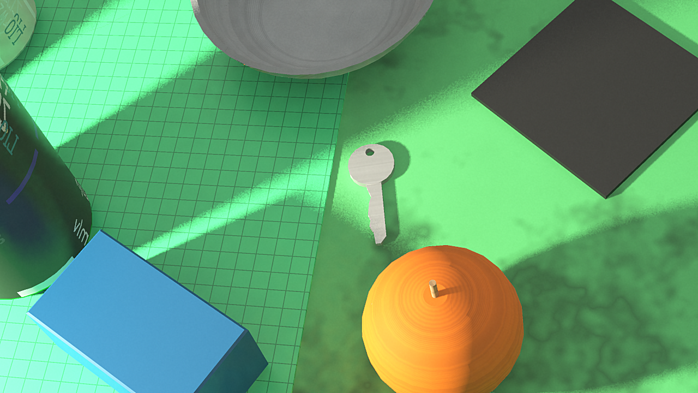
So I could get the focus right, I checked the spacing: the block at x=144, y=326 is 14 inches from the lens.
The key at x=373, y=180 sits 15.7 inches from the camera.
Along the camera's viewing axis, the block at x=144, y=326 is 14 inches out.
